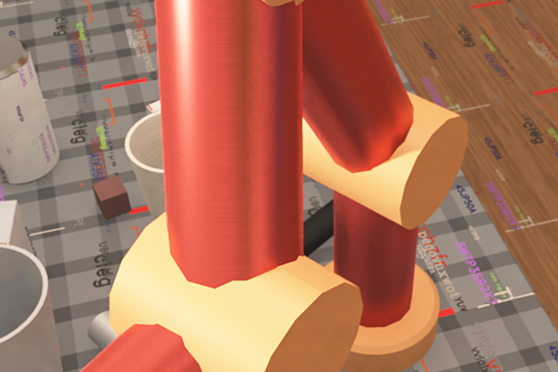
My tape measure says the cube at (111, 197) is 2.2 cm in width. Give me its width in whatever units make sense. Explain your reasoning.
Physical span = 2.2 cm (as stated)
No estimate is needed, so the answer is 2.2 cm.
